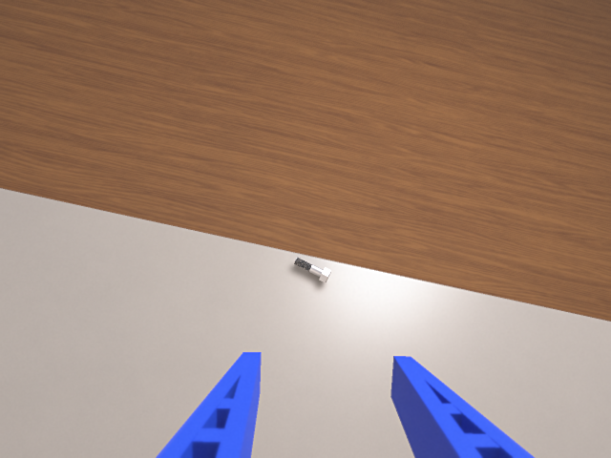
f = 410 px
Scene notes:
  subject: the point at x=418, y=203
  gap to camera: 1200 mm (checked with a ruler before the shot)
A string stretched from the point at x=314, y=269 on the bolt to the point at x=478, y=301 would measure 112 mm.
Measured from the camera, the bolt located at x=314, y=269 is 258 mm away.
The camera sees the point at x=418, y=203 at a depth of 1200 mm.
